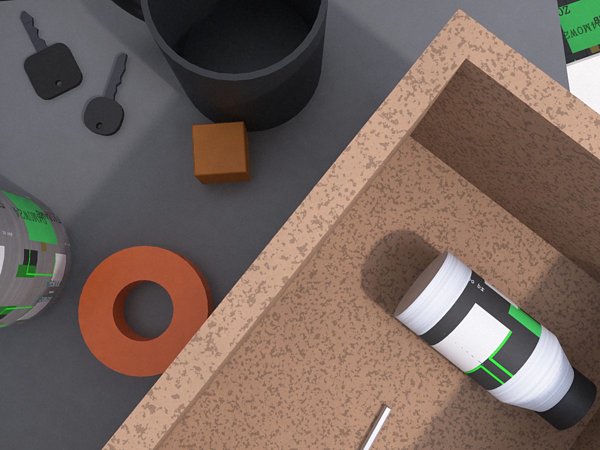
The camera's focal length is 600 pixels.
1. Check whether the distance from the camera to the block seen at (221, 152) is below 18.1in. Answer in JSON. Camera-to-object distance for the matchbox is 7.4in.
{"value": true}
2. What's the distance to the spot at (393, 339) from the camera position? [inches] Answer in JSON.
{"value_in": 13}
